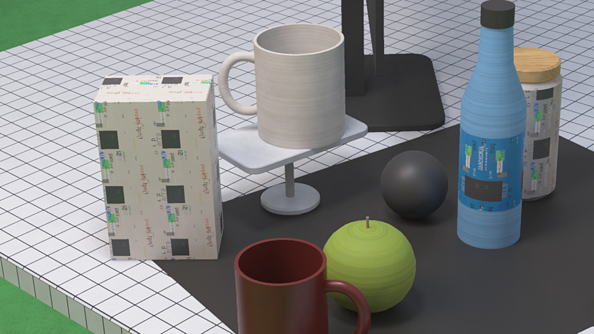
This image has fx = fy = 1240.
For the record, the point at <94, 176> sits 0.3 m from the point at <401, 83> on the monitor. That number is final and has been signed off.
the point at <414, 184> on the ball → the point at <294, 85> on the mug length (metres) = 0.111
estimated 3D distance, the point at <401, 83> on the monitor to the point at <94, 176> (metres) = 0.3
